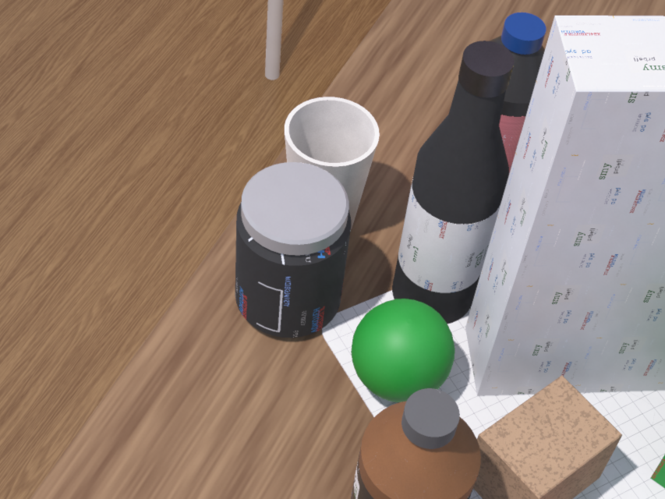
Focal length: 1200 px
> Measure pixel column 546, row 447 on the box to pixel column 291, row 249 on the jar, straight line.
20 cm.
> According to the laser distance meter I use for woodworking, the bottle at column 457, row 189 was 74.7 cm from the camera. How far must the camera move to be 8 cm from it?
66.7 cm.
